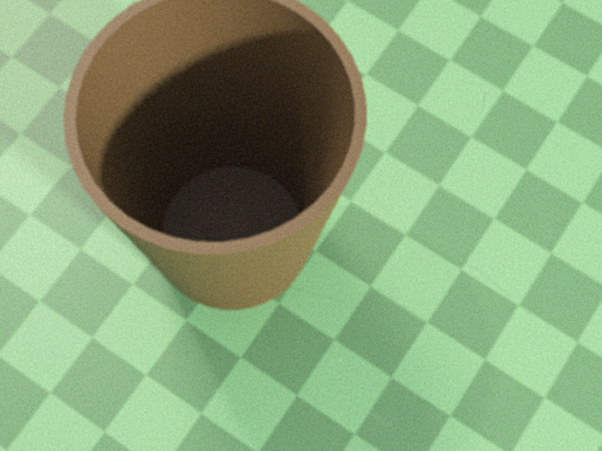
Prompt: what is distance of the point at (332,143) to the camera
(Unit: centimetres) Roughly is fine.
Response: 27

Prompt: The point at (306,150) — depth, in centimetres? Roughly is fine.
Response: 29

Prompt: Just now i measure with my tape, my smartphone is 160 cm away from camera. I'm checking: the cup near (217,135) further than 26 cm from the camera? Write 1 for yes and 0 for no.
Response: 1

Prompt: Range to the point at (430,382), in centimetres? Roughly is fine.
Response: 31

